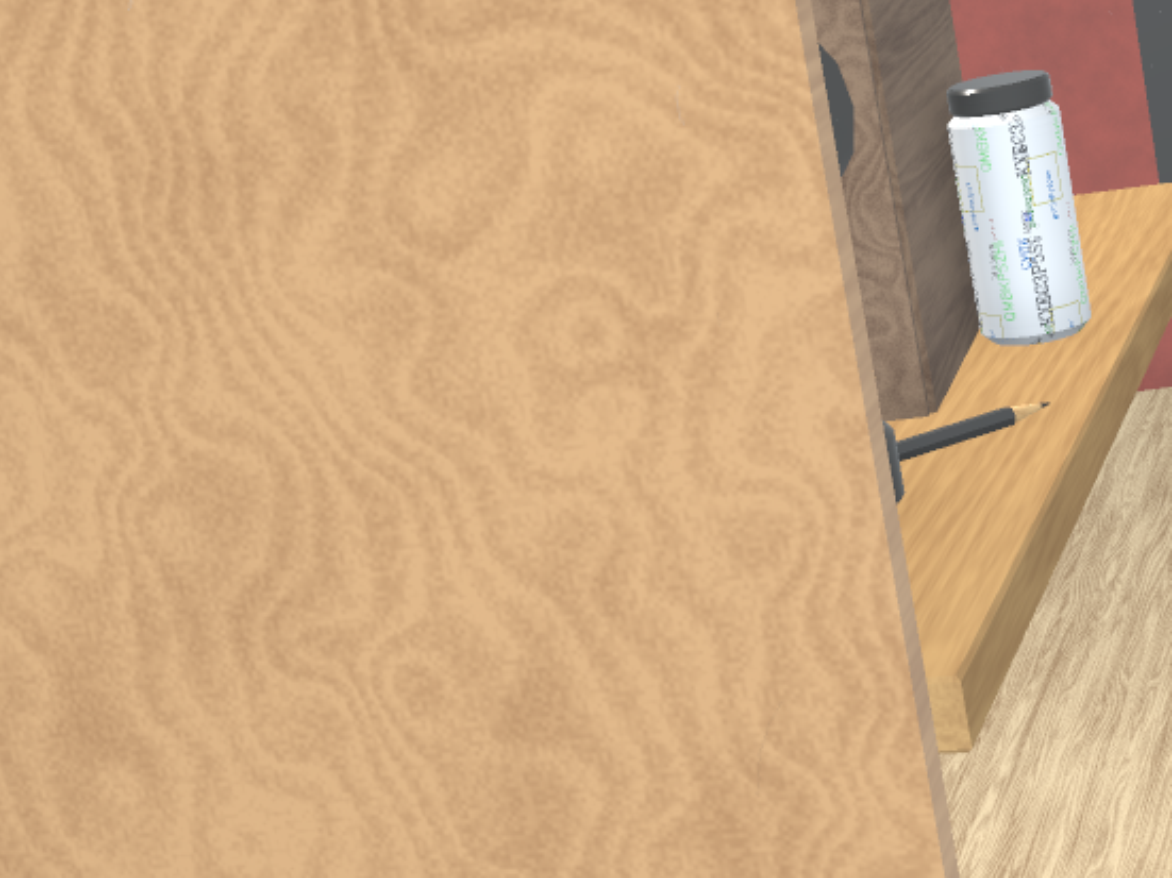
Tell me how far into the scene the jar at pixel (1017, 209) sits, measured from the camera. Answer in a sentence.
It's roughly 151 cm from the lens.
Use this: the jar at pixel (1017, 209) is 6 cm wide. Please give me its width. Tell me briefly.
Based on your figure, 6 cm.
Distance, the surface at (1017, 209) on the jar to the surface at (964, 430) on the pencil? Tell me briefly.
Straight line: 20 cm.
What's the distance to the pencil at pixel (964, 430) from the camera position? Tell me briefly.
136 cm.
